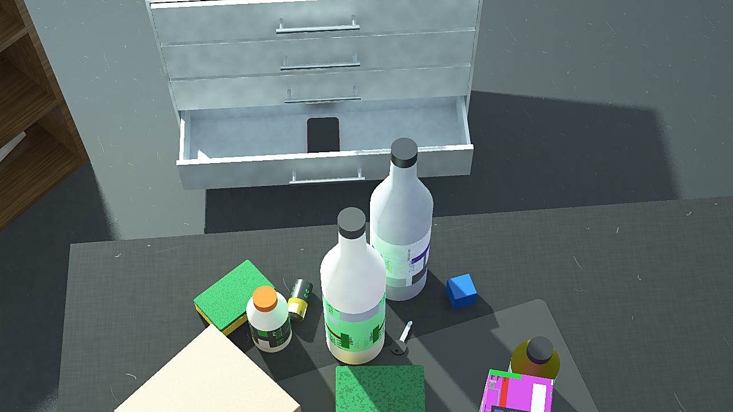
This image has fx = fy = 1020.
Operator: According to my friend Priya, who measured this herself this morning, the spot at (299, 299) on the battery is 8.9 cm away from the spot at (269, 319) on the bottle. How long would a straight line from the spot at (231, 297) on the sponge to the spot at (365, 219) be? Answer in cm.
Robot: 33.2 cm
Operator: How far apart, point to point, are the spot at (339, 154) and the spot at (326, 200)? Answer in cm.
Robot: 22.3 cm
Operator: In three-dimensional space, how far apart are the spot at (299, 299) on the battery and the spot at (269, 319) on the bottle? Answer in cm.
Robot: 8.9 cm
